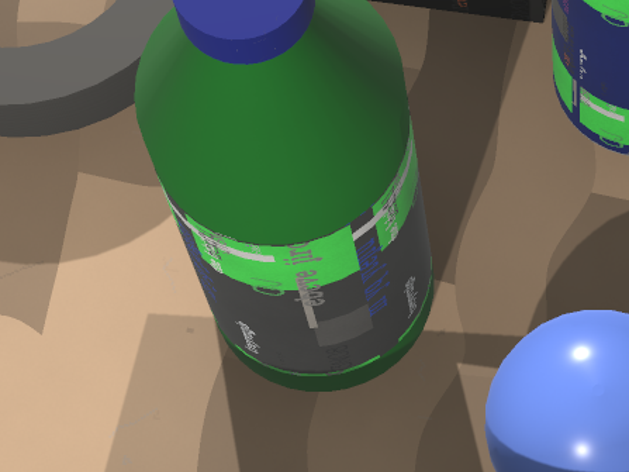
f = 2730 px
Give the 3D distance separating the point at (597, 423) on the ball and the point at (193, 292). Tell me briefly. ~5.5 inches
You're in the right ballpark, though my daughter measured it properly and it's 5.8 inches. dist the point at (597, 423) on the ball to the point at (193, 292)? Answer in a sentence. It's 5.8 inches, as stated.
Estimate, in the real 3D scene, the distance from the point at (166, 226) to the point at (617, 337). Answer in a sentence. I get 6.1 inches.
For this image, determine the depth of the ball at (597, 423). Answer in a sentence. It's 28.8 inches away.
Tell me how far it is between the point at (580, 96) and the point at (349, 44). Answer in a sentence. I get 6.3 inches.
